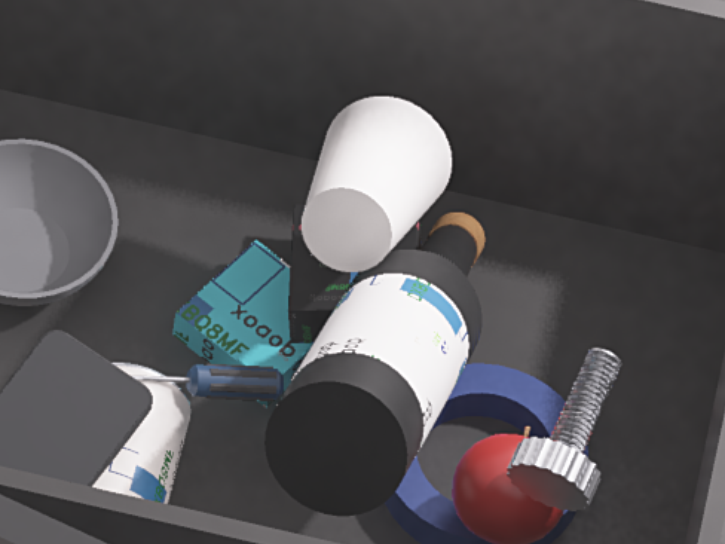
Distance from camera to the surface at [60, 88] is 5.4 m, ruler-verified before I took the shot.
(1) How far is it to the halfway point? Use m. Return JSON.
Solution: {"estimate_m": 2.7}
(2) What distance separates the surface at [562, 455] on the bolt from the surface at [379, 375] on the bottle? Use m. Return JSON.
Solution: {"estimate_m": 0.19}
